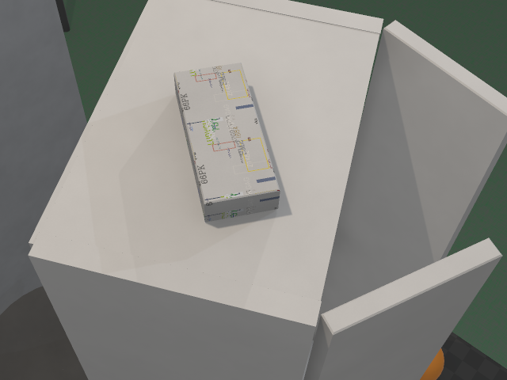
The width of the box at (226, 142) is 1.9 inches.
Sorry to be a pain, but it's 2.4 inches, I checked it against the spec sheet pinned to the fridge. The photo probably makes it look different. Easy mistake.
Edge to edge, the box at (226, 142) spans 2.4 inches.
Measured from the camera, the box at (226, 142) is 22.9 inches away.
